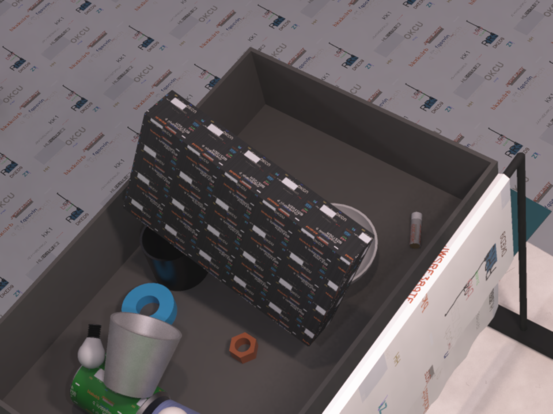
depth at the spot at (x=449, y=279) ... 122 cm
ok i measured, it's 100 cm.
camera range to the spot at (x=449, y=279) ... 100 cm
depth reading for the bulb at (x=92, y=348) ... 125 cm
